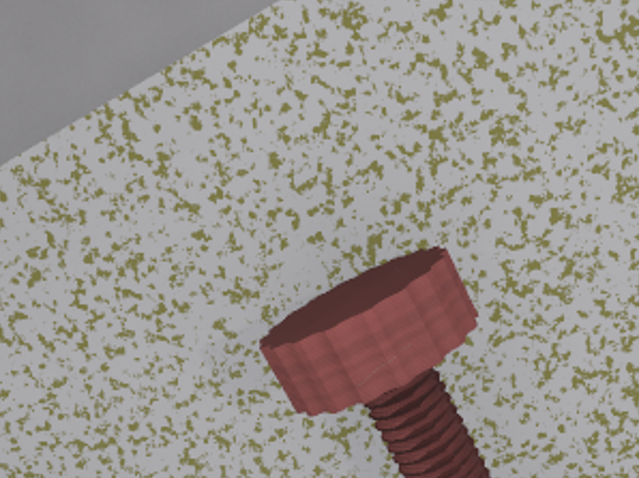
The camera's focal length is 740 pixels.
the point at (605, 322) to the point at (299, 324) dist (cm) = 8.2
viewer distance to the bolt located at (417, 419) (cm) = 16.3
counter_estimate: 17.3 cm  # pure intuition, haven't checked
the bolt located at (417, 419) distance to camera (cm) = 16.3
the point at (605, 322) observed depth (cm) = 18.6
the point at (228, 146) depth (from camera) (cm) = 19.1
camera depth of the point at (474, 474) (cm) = 16.7
